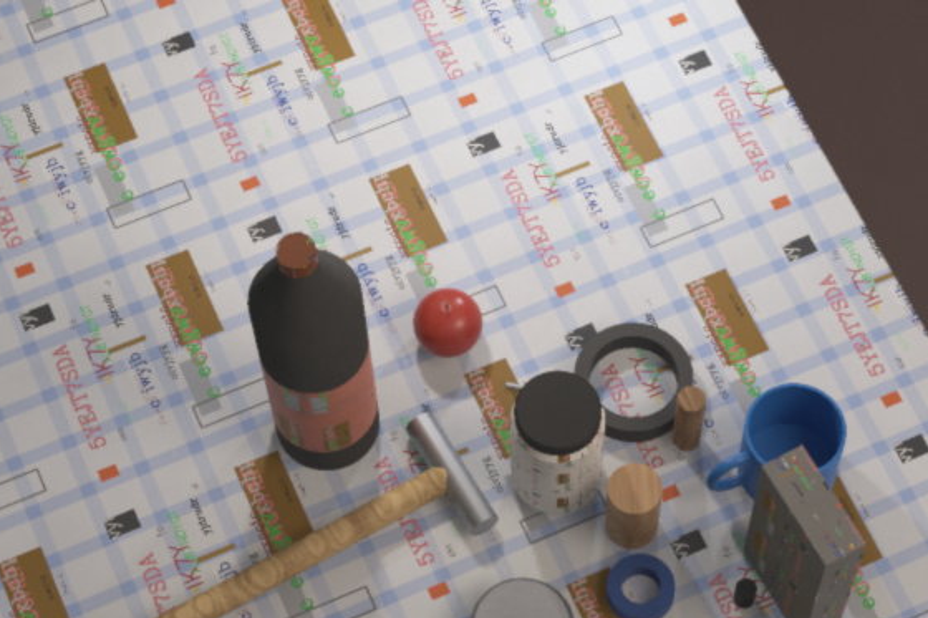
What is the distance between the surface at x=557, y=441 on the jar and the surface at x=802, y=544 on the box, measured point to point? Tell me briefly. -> approx 0.21 meters
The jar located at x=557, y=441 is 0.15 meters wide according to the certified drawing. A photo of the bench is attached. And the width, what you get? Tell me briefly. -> 0.15 meters
